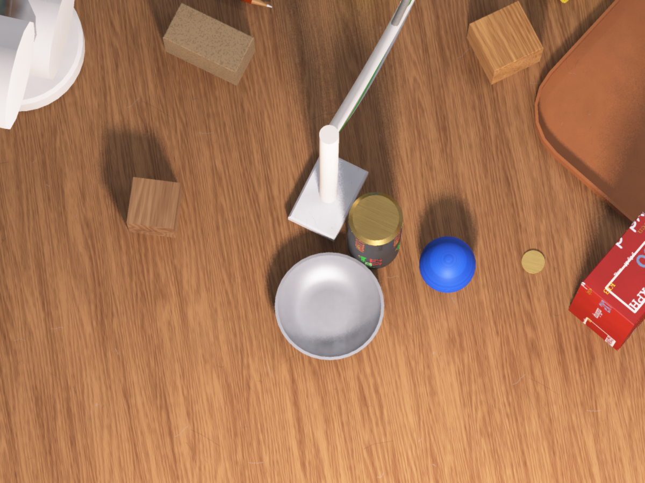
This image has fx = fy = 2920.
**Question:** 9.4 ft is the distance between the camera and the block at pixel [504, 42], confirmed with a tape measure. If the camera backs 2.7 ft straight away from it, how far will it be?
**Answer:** 12.1 ft.

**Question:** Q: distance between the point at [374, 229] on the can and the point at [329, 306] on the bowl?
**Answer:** Roughly 0.5 ft.

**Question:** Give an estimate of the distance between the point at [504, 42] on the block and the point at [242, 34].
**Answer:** Roughly 0.8 ft.

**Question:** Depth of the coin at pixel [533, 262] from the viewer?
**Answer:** Roughly 9.4 ft.

